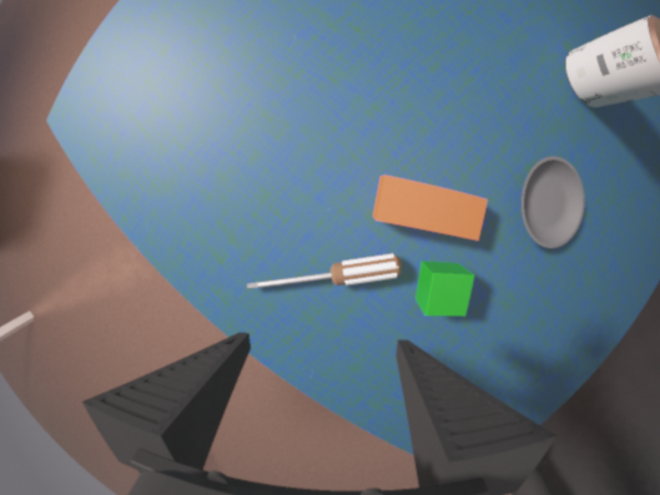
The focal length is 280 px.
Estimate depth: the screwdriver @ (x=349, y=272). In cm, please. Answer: approx. 21.3 cm
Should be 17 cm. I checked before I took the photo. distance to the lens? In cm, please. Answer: 17 cm
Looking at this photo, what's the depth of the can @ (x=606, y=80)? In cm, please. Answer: approx. 10.2 cm
